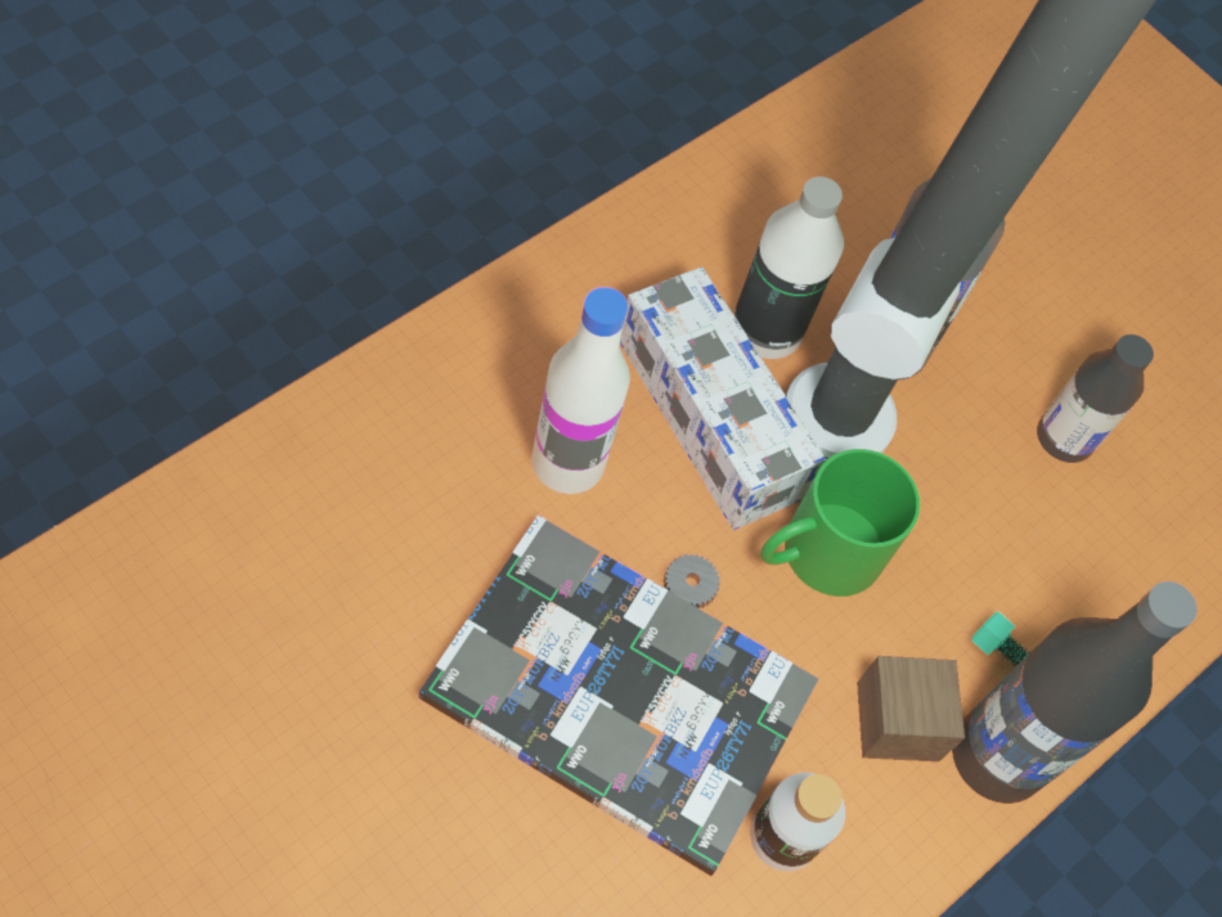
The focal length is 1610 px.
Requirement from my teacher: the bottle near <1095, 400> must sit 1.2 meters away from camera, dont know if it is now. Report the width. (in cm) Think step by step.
Depth ≈ 128.9 cm
Opposite edges: (1073, 376), (1122, 417)
Size in pixels = sqrt((1122 - 1073)^2 + (417 - 376)^2) = 64 px
Physical size = depth * size in pixels / focal length = 128.9 * 64 / 1610 = 5.1 cm
